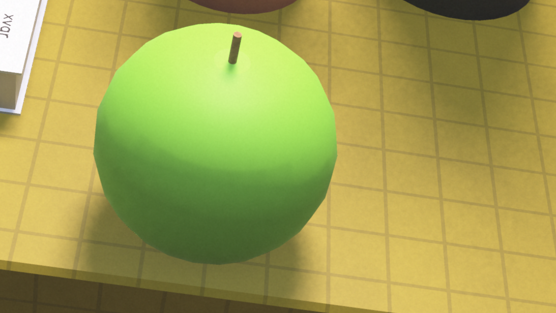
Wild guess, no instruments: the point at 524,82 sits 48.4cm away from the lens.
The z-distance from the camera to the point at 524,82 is 46cm.
